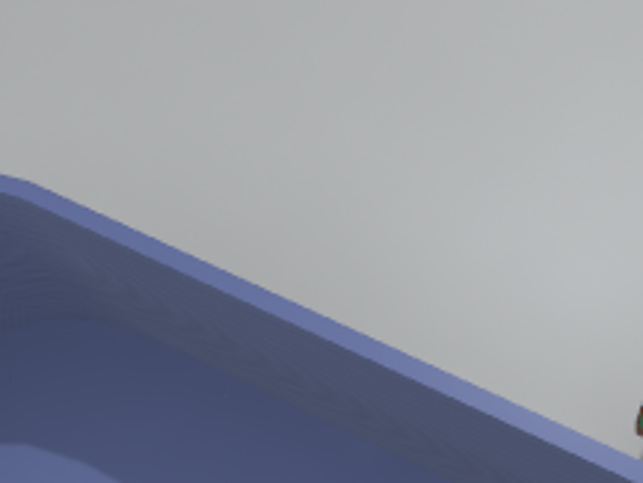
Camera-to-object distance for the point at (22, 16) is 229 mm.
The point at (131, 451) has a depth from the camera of 177 mm.
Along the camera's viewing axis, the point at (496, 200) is 187 mm out.
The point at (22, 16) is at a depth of 229 mm.
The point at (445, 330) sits 178 mm from the camera.
